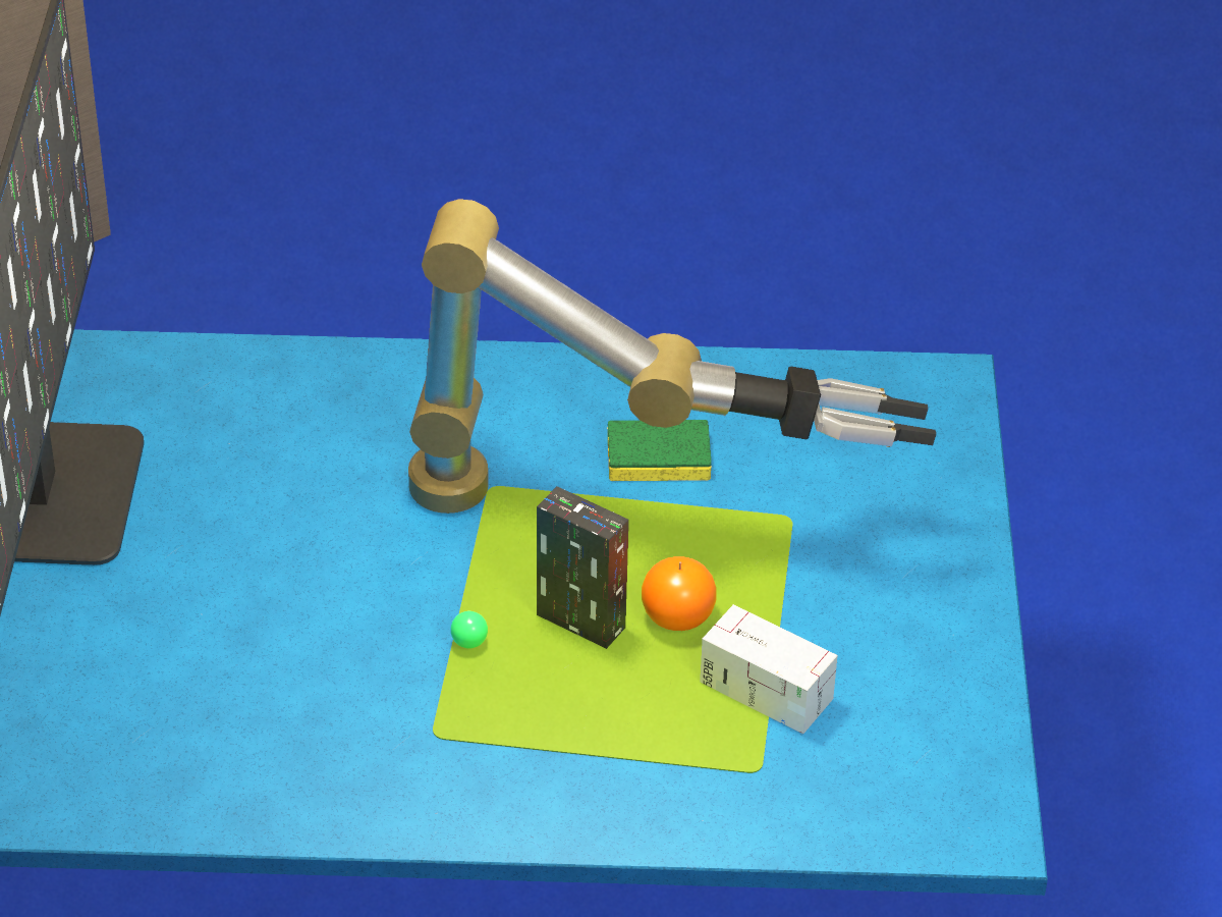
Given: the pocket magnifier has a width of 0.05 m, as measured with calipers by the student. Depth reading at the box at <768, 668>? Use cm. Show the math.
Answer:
True span ≈ 8.9 cm
Opposite edges: (748, 706), (786, 630)
Apparent span = √((786 - 748)² + (706 - 630)²) = 85 px
Focal length ≈ 3110 px
Distance = focal length × true span / apparent span = 3110 × 8.9 / 85 = 325.6 cm
